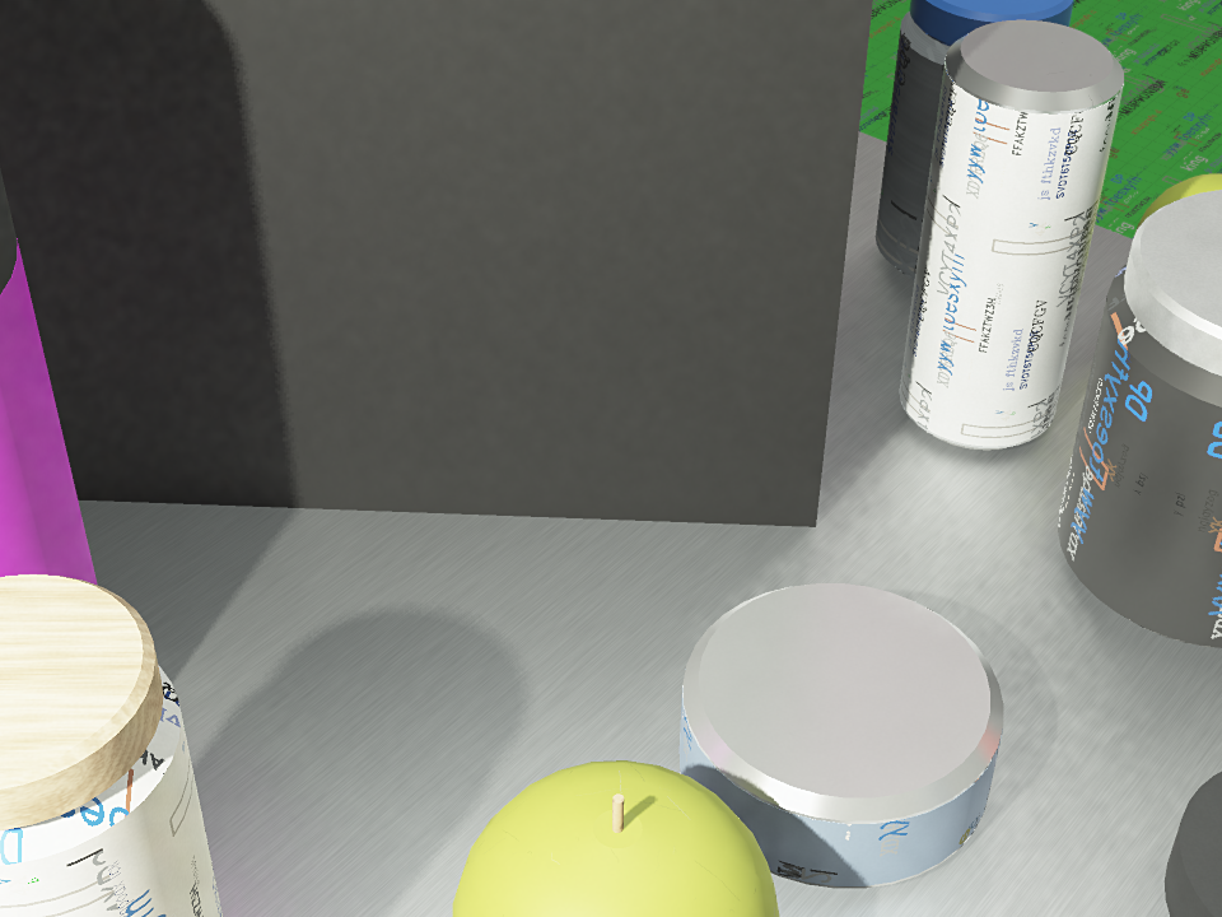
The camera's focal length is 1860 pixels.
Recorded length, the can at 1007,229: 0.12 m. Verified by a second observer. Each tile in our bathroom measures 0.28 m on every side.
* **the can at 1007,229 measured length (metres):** 0.12
